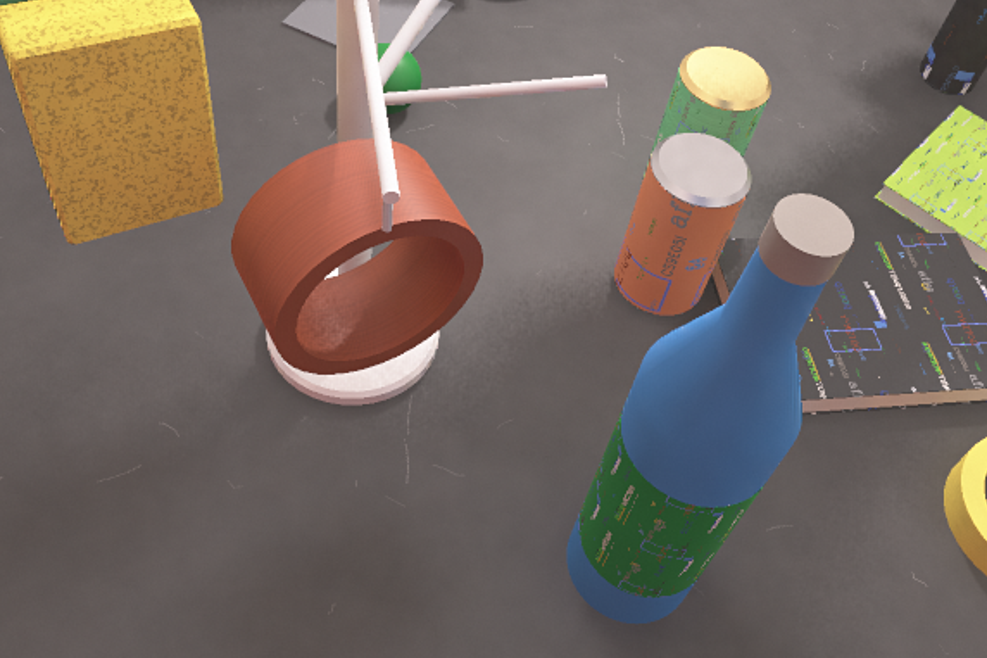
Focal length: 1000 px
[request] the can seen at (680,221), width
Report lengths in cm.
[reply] ~6.3 centimeters
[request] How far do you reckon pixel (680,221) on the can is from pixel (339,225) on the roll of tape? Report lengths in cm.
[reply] ~30.2 centimeters
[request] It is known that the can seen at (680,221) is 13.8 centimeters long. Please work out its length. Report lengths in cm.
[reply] 13.8 centimeters
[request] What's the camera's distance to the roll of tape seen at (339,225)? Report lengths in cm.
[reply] ~40.3 centimeters
